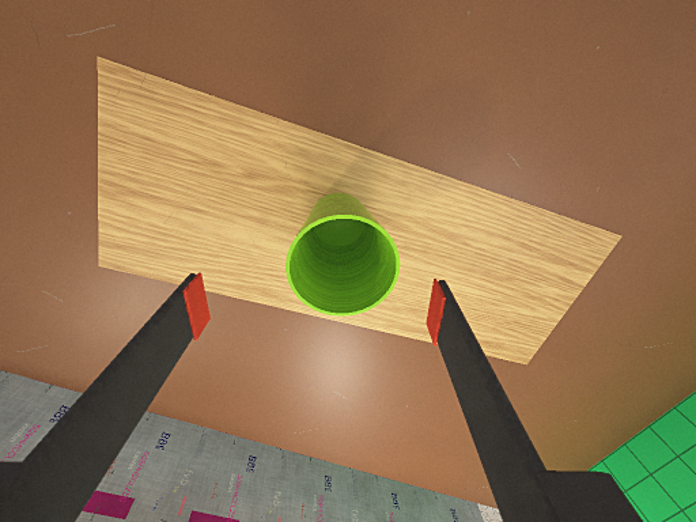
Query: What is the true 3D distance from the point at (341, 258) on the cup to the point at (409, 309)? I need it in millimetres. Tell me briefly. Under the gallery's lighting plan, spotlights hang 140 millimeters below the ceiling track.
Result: Estimated: 129 millimeters.
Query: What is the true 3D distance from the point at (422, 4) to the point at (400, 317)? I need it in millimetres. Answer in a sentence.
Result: They're about 325 millimeters apart.
